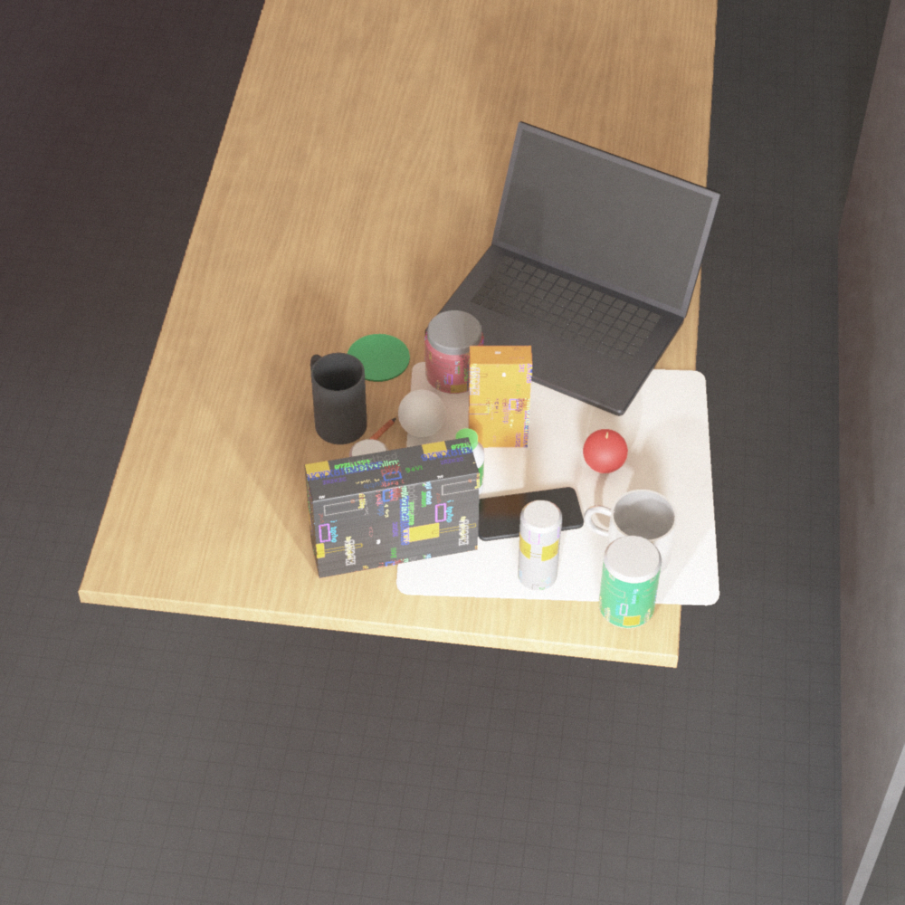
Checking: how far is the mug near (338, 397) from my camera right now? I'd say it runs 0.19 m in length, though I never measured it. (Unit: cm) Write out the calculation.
True size ≈ 12.8 cm
Edges: (336, 353), (341, 443)
Apparent size = √((341 - 336)² + (443 - 353)²) = 90 px
Focal length ≈ 1860 px
Distance = focal length · true size / apparent size = 1860 · 12.8 / 90 = 264.5 cm
